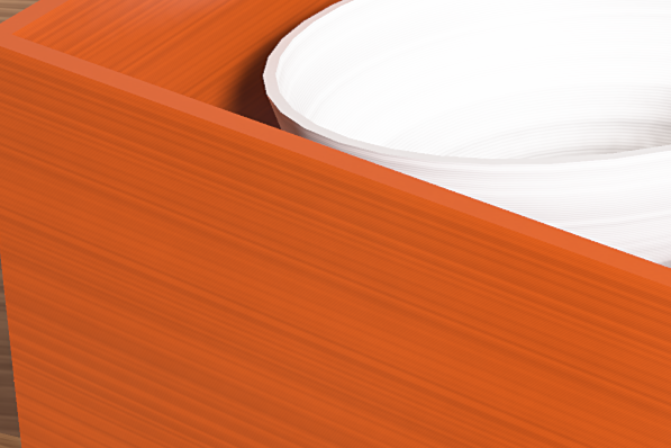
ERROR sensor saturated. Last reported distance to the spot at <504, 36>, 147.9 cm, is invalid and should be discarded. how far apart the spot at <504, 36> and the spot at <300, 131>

11.2 cm

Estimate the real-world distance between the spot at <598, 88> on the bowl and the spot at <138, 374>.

15.8 cm

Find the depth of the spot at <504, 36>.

54.8 cm

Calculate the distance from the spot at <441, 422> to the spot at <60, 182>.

10.1 cm

